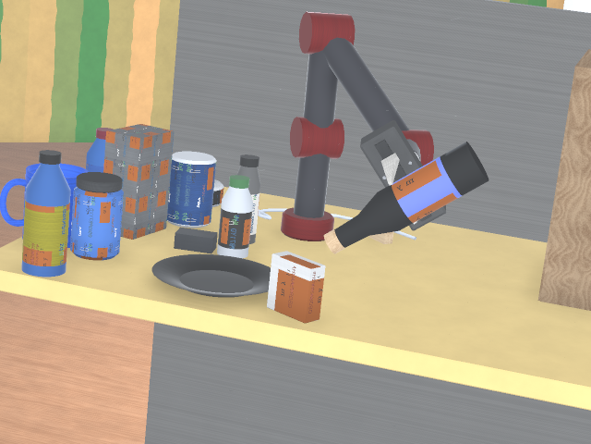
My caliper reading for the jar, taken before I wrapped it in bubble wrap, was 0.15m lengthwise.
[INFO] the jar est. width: 0.08m.
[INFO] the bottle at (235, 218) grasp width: 0.05m.
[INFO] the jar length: 0.15m.
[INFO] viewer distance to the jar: 2.3m.
